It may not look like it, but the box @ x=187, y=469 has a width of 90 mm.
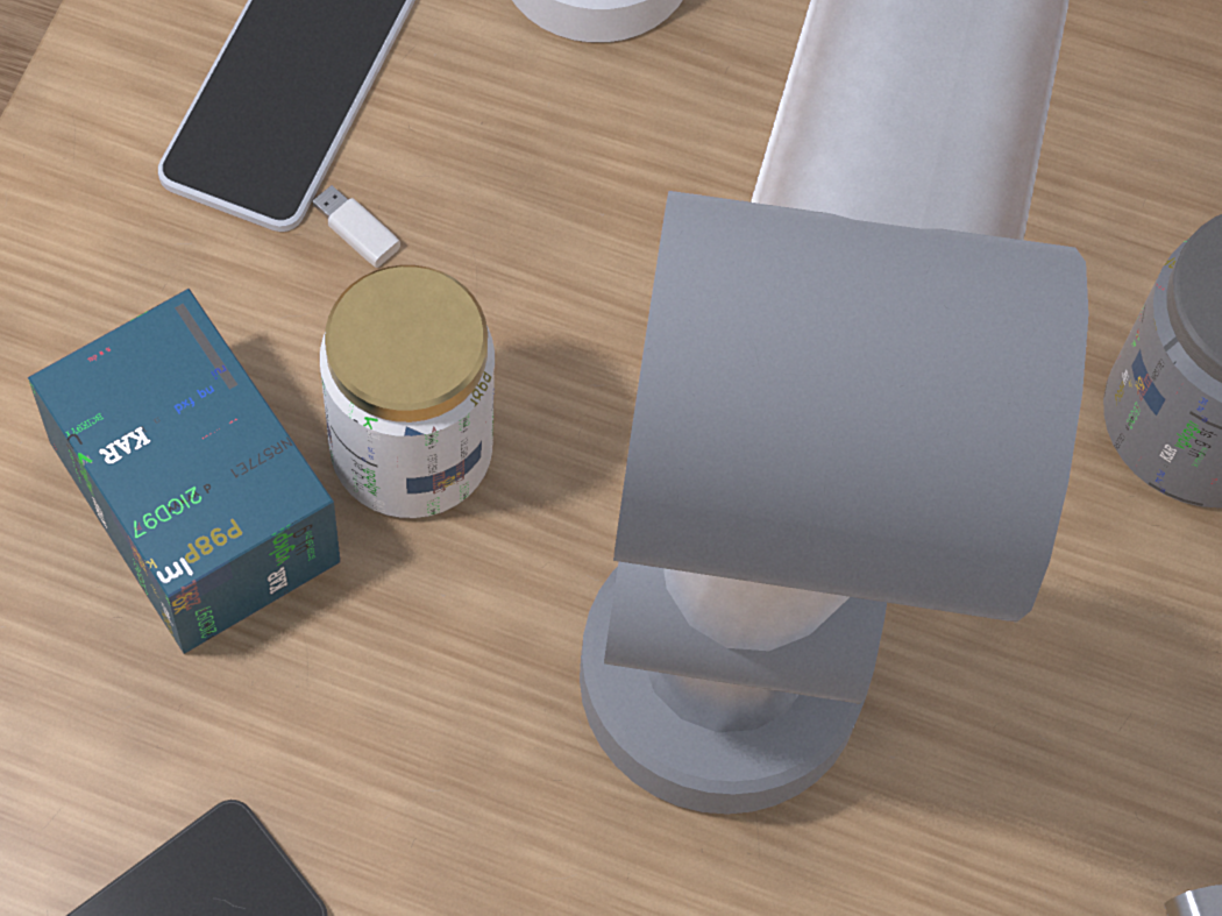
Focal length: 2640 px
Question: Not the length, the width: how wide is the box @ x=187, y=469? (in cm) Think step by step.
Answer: Real size ≈ 9.0 cm (given)
There's nothing to calculate: the width is 9.0 cm.
